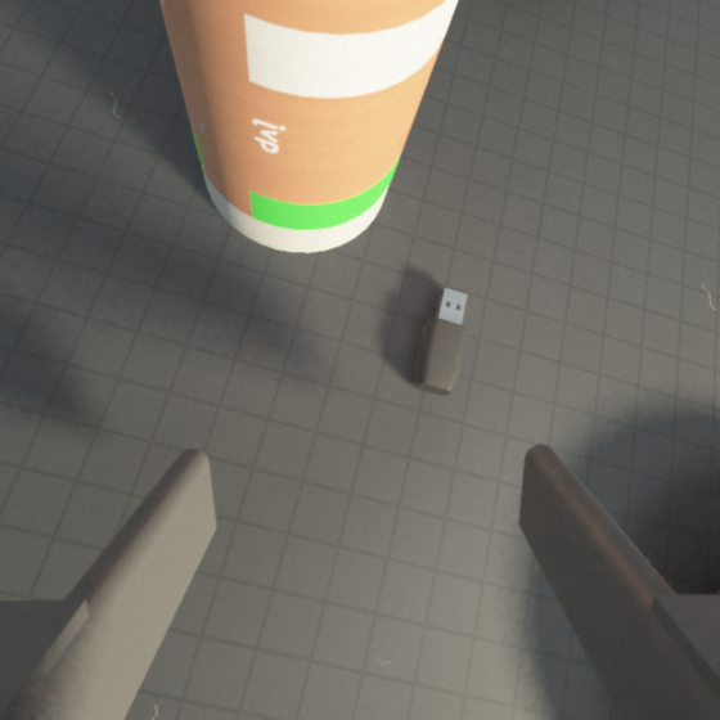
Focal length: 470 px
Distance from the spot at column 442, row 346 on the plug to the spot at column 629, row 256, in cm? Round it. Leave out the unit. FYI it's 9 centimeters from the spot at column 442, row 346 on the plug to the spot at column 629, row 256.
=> 9
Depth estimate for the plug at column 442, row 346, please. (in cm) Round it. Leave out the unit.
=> 14
